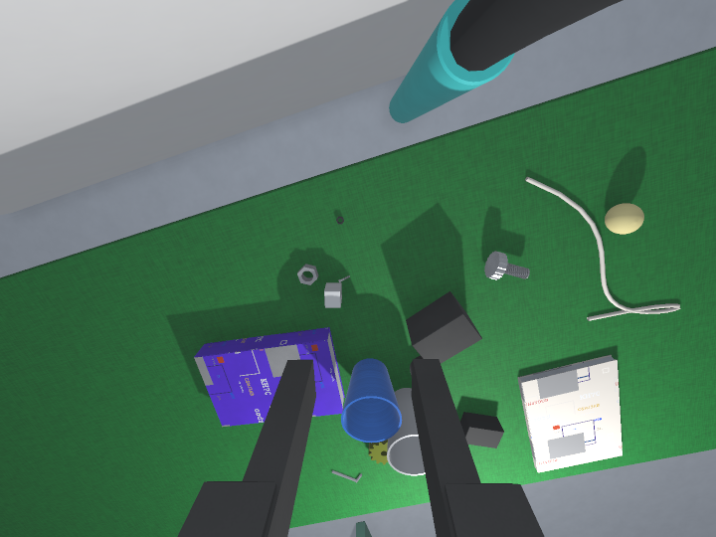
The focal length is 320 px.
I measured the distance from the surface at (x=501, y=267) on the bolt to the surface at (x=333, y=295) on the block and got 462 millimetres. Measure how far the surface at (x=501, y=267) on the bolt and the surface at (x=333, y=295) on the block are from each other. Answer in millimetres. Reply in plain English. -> From what you told me, 462 millimetres.
